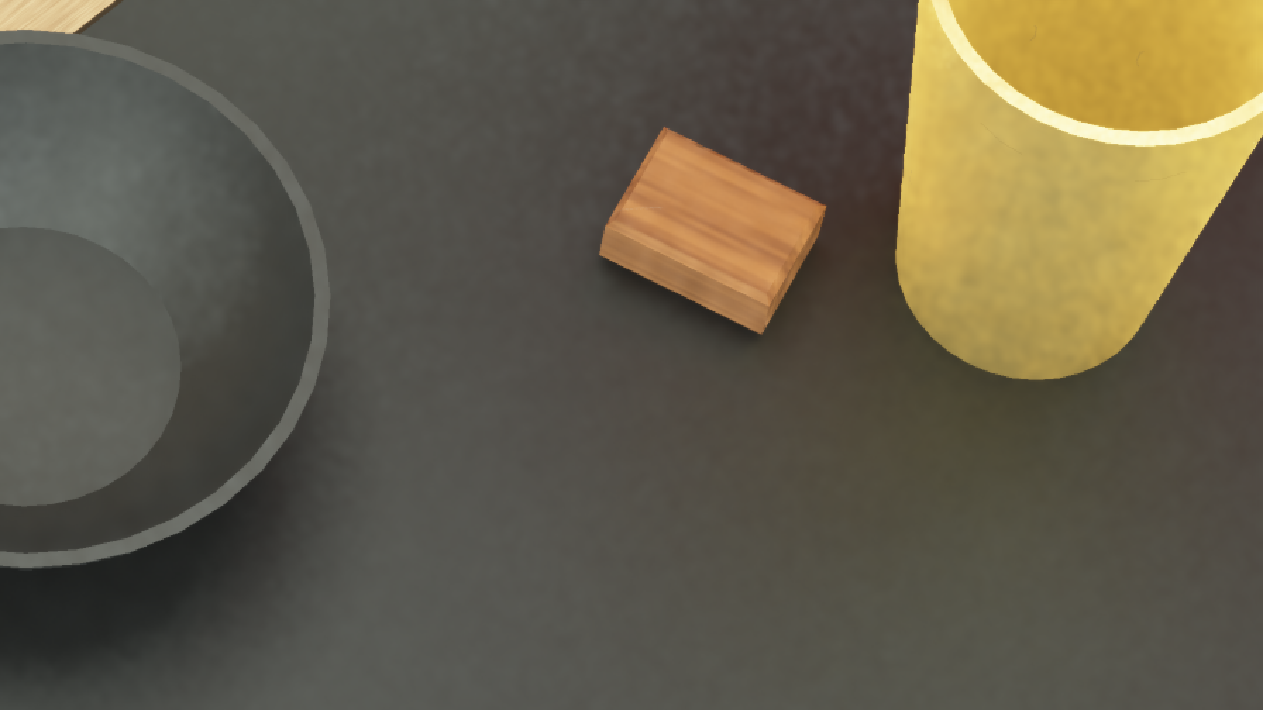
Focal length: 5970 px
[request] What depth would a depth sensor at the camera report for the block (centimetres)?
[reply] 118.2 cm.
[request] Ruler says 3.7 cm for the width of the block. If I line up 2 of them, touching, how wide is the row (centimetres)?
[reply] 7.4 cm.
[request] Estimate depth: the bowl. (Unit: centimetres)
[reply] 116.9 cm.
